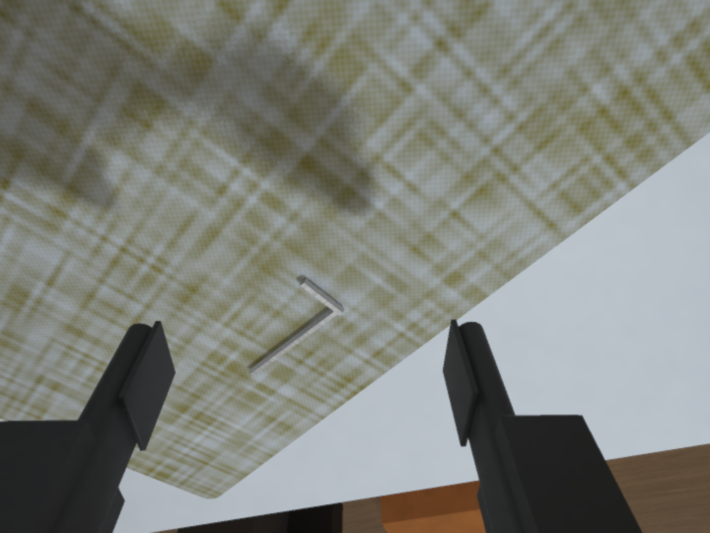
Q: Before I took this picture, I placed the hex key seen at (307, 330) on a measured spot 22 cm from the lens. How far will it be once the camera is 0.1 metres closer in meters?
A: 0.12 metres
